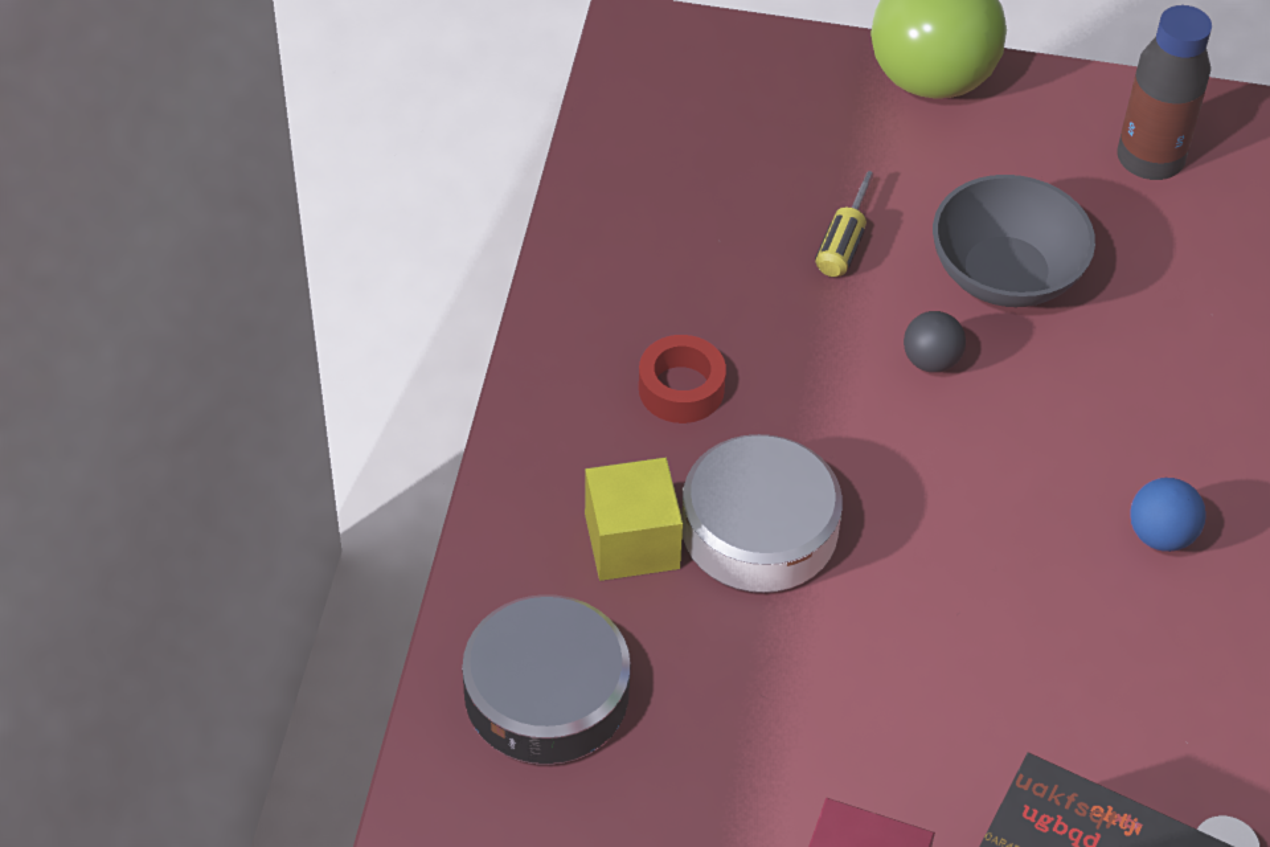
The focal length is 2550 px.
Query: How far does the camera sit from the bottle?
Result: 149 centimetres
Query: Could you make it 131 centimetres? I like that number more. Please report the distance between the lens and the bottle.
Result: 149 centimetres
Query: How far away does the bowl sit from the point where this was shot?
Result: 151 centimetres
